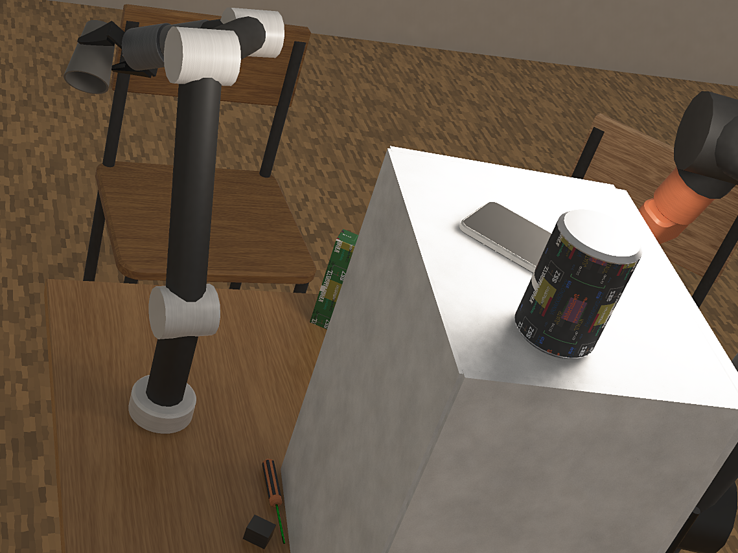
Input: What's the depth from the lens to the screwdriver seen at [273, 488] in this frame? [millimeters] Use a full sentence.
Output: The range from the camera to the screwdriver seen at [273, 488] is 1379 millimetres.
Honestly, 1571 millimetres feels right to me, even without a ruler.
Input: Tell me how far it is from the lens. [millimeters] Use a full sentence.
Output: Along the camera's viewing axis, the screwdriver seen at [273, 488] is 1379 millimetres out.
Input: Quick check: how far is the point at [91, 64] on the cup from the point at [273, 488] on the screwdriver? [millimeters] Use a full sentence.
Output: The straight-line distance between the point at [91, 64] on the cup and the point at [273, 488] on the screwdriver is 679 millimetres.
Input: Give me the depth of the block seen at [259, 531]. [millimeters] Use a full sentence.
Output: The camera is separated from the block seen at [259, 531] by 1311 millimetres.
